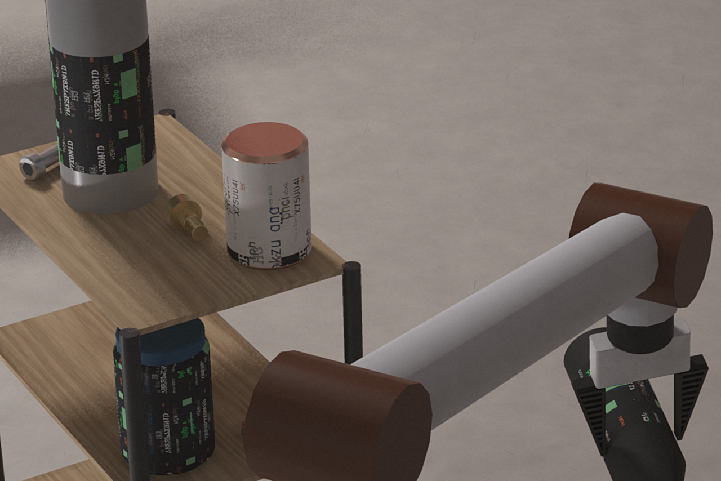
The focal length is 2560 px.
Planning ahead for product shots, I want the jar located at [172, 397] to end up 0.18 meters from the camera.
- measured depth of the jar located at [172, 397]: 2.22 meters
